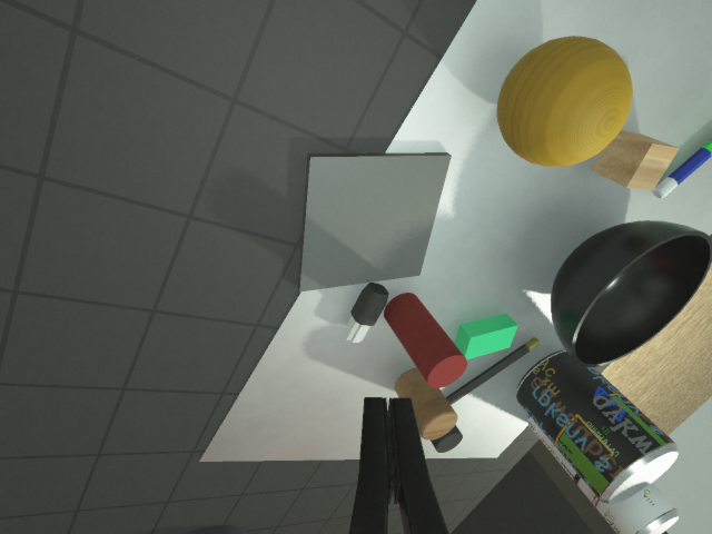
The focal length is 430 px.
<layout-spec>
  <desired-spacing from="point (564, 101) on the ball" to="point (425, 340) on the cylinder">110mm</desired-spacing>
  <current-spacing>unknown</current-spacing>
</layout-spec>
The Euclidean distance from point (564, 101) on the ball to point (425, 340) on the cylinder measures 137mm.
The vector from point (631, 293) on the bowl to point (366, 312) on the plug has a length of 238mm.
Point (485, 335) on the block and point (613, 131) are 169mm apart.
